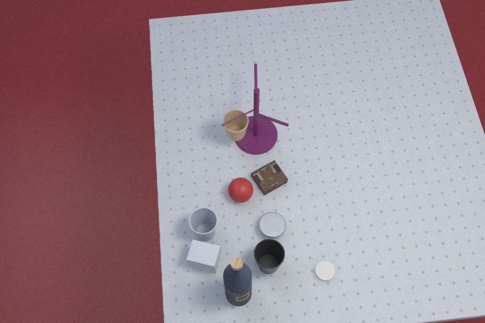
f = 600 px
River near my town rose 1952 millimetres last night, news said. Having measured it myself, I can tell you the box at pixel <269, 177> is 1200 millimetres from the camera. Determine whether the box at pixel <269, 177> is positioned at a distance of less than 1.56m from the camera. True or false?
True
